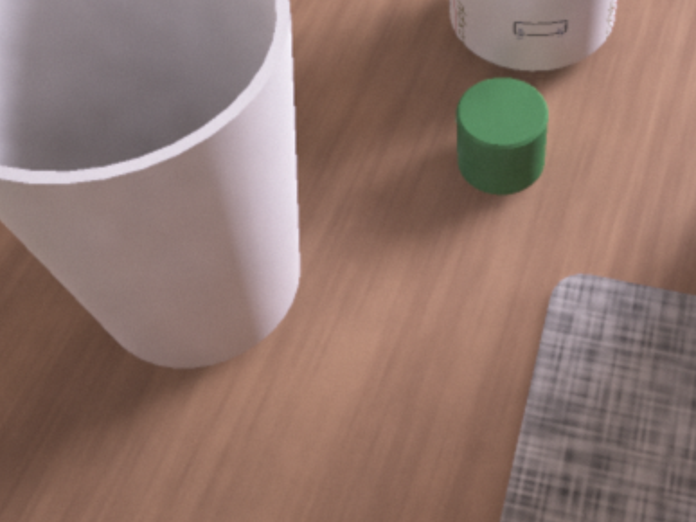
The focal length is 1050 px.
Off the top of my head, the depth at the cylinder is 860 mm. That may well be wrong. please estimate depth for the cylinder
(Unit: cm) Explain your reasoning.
Real size ≈ 2.7 cm
Opposite edges: (457, 135), (545, 135)
Apparent size = 545 − 457 = 88 px
Depth = focal length × real size / apparent size = 1050 × 2.7 / 88 = 32.2 cm
